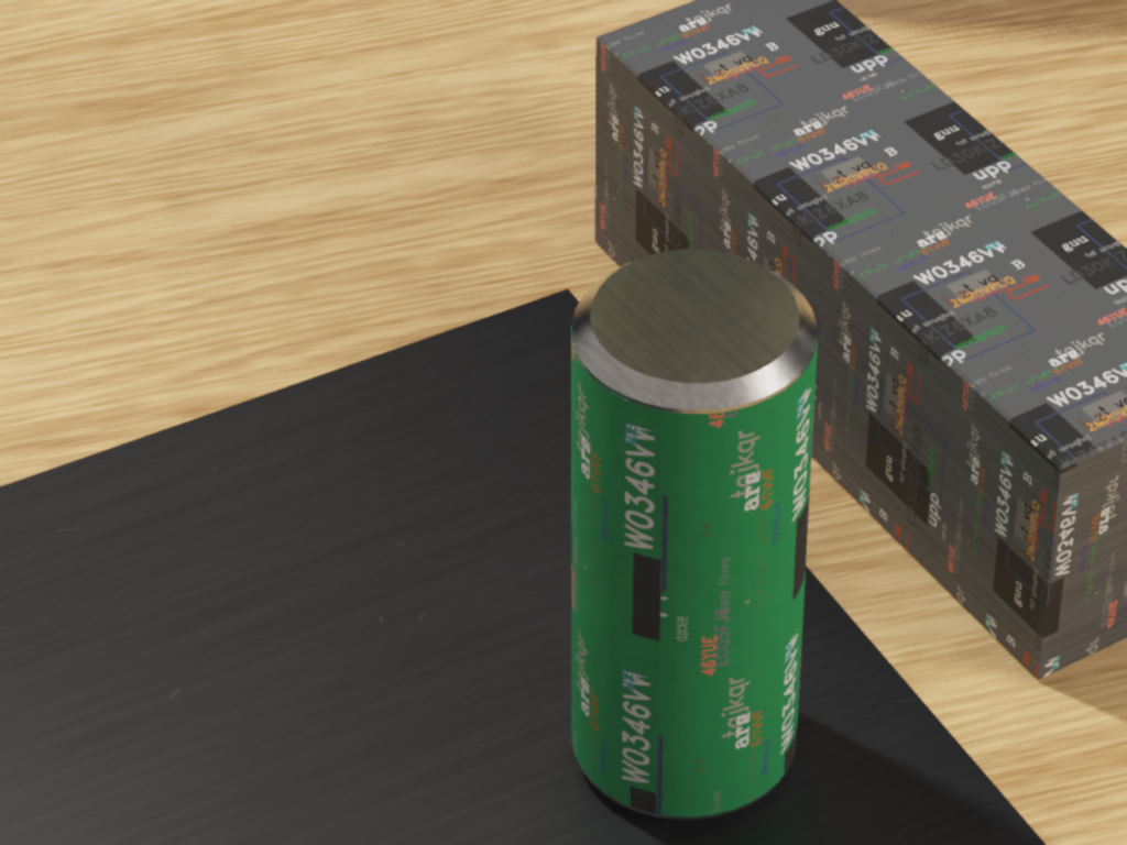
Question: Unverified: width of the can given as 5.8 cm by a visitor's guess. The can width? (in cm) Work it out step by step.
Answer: Depth ~ 87.7 cm
Edge pixels: (571, 534), (807, 534)
Size in pixels = 807 - 571 = 236 px
Focal length ~ 3950 px
Physical size = depth * size in pixels / focal length = 87.7 * 236 / 3950 = 5.2 cm
